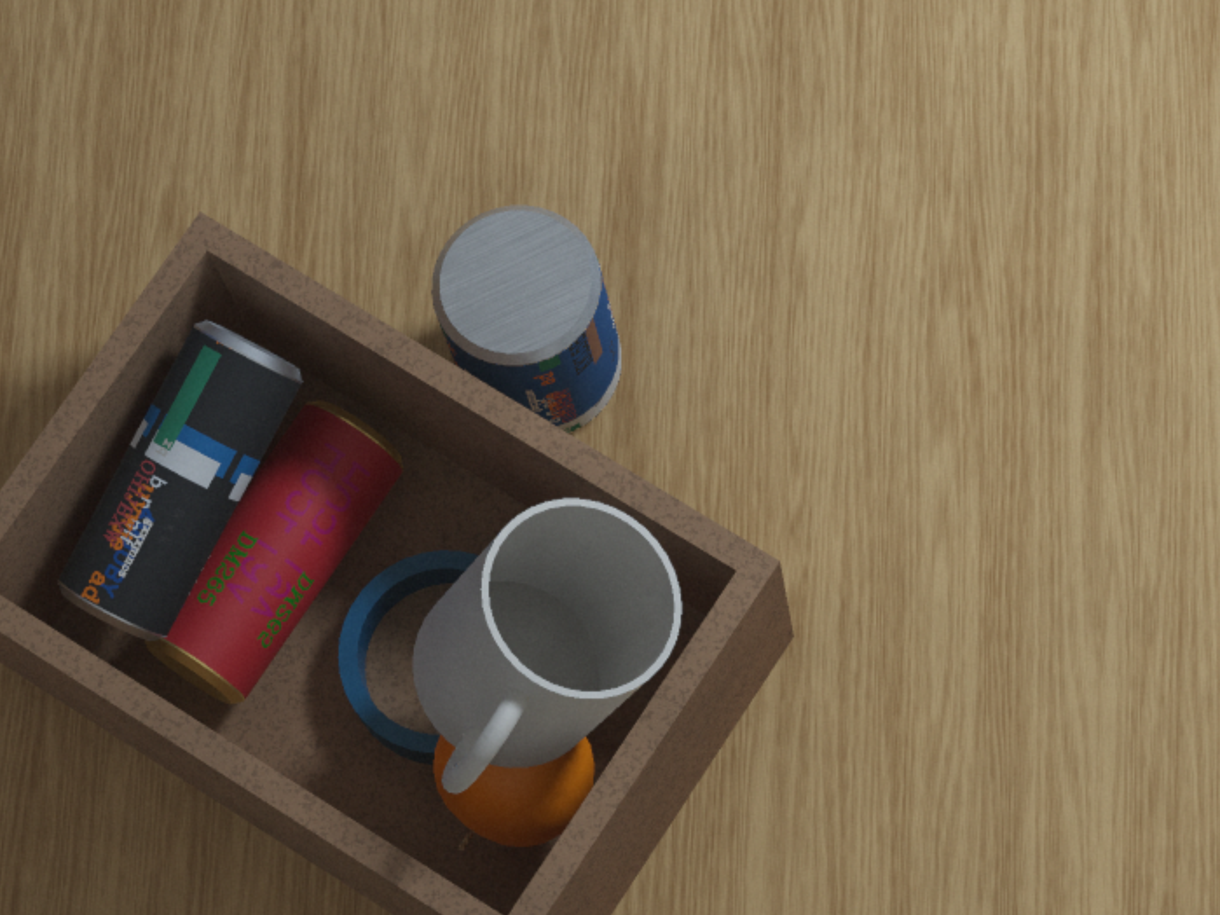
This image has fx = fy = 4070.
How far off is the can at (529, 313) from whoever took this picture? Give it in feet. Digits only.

5.8

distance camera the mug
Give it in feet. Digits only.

5.7

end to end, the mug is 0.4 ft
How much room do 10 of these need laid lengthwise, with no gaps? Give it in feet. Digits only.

4

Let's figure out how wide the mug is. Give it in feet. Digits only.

0.3

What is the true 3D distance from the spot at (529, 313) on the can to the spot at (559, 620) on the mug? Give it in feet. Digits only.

0.4

